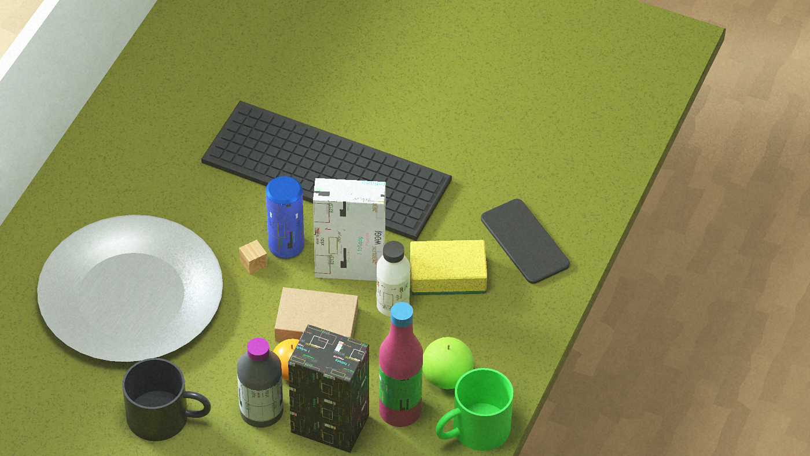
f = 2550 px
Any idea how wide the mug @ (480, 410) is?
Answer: around 8cm
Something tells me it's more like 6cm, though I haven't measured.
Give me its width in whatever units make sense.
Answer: around 8cm
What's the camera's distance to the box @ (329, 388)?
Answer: around 345cm
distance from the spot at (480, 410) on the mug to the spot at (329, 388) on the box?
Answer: around 26cm
